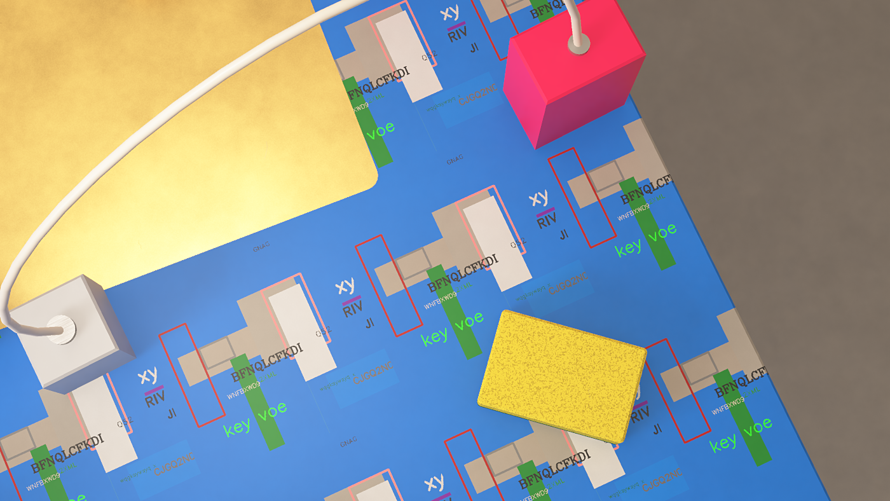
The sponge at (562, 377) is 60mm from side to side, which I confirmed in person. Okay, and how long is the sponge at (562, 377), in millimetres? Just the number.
90
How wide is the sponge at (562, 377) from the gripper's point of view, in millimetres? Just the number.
60
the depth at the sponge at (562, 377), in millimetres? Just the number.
933
